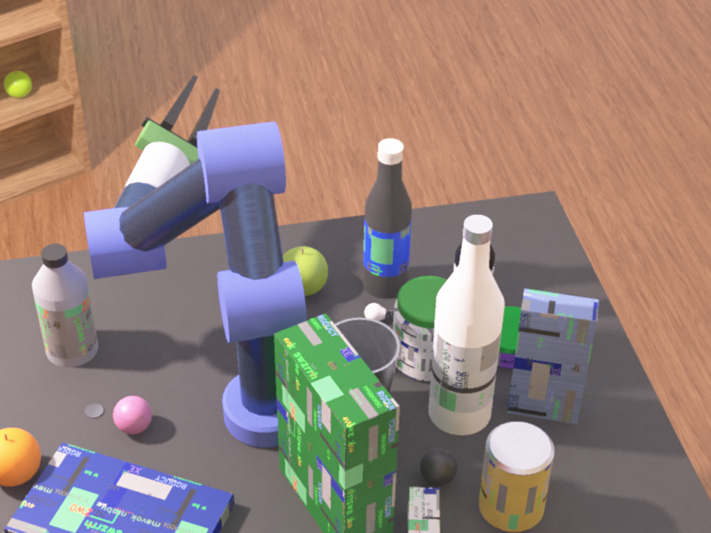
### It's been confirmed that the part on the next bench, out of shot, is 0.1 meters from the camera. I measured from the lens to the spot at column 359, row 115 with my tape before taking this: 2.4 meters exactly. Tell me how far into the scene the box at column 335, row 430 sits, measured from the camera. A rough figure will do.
1 meter from the camera.

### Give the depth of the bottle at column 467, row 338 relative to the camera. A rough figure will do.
1.1 meters from the camera.

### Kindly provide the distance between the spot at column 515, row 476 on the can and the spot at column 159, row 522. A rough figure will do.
I get 0.3 meters.

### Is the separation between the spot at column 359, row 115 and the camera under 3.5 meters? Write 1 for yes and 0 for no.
1

